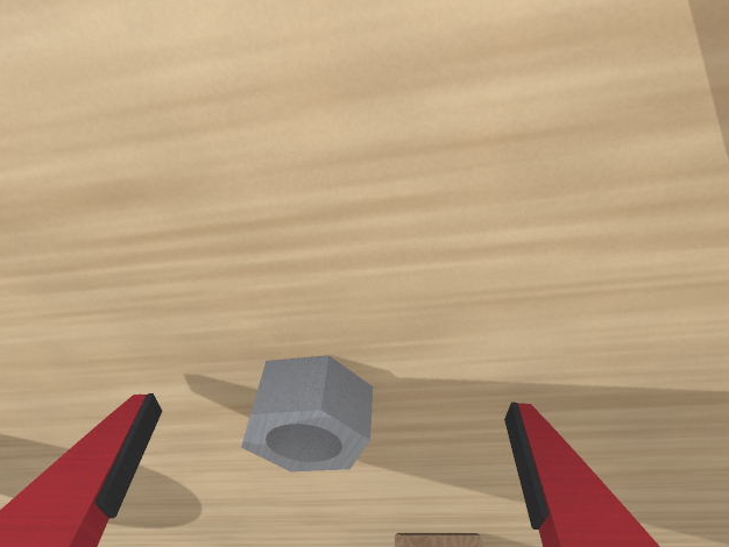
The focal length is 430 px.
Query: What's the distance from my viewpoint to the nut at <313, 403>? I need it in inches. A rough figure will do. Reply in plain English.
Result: The range from the camera to the nut at <313, 403> is 4 inches.
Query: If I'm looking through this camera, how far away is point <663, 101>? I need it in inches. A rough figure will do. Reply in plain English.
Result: Measured from the camera, point <663, 101> is 3 inches away.
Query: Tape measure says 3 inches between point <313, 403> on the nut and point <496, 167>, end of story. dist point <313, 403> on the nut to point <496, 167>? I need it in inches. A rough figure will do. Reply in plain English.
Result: Going straight from point <313, 403> on the nut to point <496, 167> covers 3 inches.
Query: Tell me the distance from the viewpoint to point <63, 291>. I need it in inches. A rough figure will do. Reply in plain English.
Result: The depth of point <63, 291> is 5 inches.
